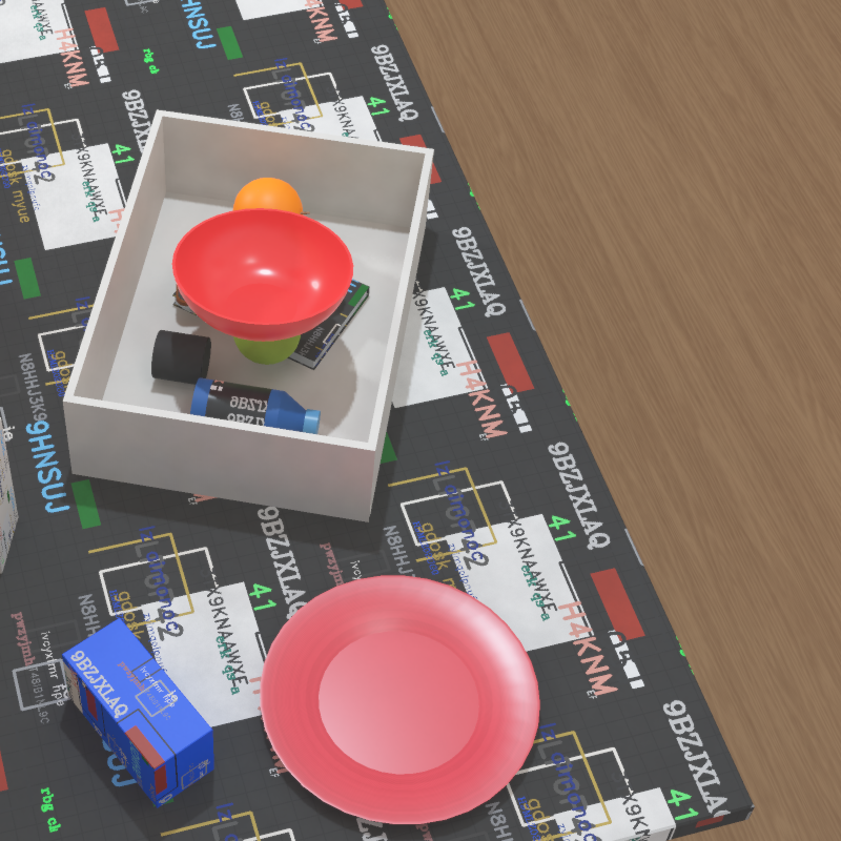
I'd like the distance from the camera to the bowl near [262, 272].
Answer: I'd say 6.4 feet.
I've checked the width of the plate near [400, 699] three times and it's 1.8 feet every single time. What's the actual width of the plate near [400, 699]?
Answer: 1.8 feet
